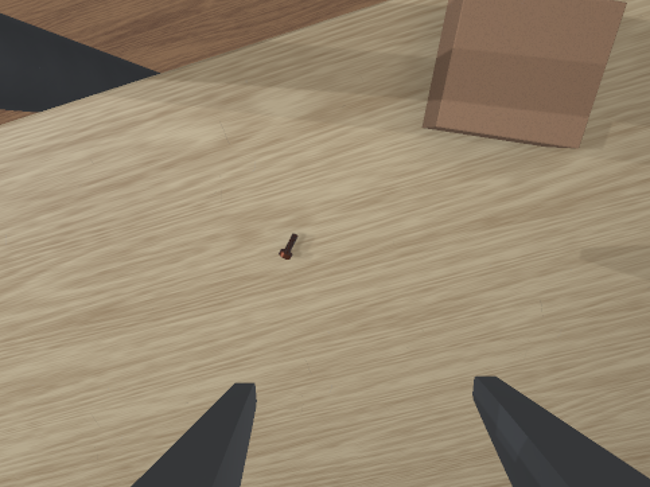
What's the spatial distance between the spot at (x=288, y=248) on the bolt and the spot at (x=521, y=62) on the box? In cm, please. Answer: 22 centimetres
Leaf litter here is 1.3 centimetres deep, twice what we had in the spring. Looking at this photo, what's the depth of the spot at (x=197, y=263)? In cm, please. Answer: 31.9 centimetres
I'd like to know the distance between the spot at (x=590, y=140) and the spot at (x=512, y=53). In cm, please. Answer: 11.7 centimetres
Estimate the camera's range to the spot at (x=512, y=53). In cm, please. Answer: 22.8 centimetres
